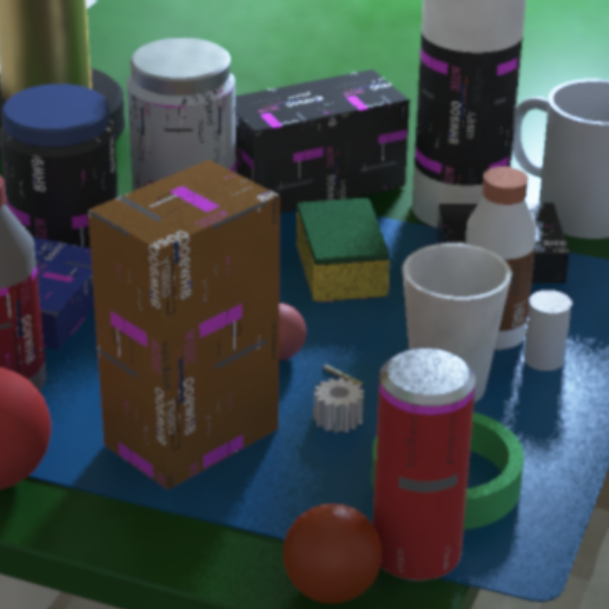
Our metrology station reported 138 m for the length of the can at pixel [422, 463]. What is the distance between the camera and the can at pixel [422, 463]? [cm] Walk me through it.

138 m can't be right, so I'll go by the picture.
Real span ≈ 13.8 cm
Endpoints: (418, 580), (428, 350)
Span in the image = √((428 - 418)² + (580 - 350)²) = 230 px
Focal length ≈ 1740 px
Depth = focal length · real span / span in the image = 1740 · 13.8 / 230 = 104.4 cm
